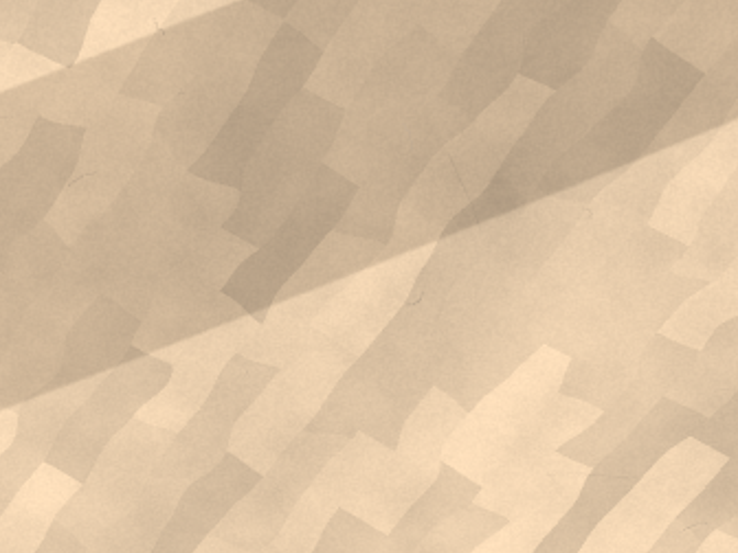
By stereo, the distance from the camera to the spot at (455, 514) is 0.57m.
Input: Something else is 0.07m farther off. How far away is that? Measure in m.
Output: 0.64
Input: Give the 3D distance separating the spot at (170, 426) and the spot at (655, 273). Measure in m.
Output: 0.162
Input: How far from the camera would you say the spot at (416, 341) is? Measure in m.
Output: 0.538
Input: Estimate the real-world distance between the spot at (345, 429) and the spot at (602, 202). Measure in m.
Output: 0.111
